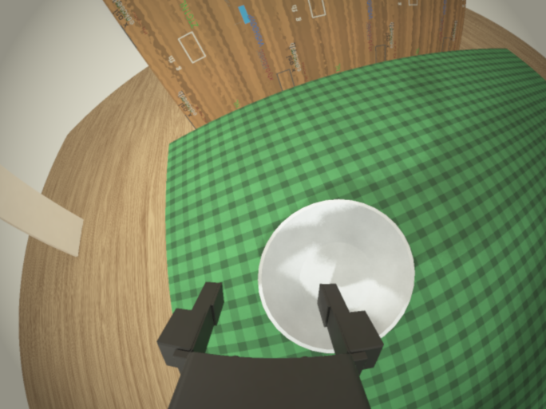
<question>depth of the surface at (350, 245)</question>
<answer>209 millimeters</answer>
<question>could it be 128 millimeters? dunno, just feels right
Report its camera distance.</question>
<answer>209 millimeters</answer>
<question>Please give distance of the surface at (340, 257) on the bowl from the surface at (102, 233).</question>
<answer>1892 millimeters</answer>
